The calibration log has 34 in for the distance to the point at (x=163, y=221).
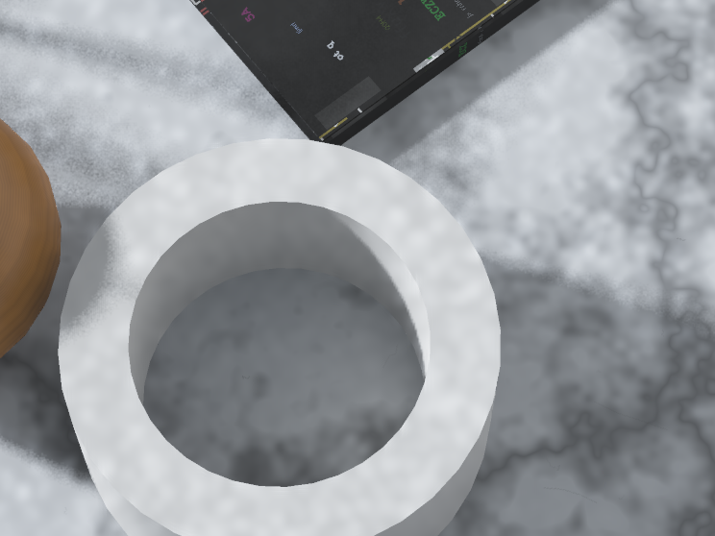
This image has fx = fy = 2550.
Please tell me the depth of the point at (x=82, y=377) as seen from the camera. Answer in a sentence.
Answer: The distance between the lens and the point at (x=82, y=377) is 33.2 in.
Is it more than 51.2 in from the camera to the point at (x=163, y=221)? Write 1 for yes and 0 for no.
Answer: 0
